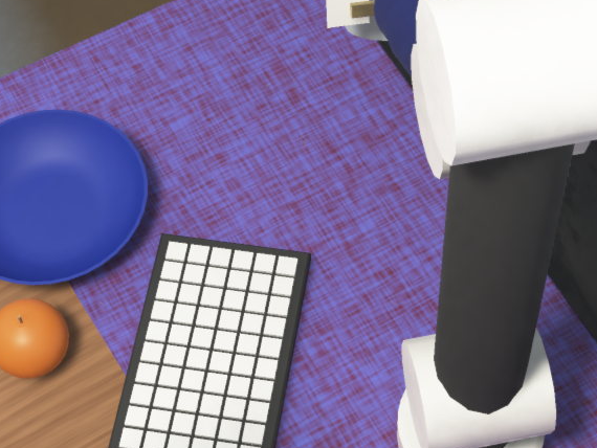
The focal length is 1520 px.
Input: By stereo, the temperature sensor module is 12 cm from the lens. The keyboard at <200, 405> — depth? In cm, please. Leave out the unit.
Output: 122.4
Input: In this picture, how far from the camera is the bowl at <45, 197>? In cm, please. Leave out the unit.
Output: 133.6
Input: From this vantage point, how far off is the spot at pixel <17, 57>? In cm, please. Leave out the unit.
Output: 245.2
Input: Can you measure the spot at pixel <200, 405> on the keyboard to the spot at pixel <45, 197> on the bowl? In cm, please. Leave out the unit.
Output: 24.9
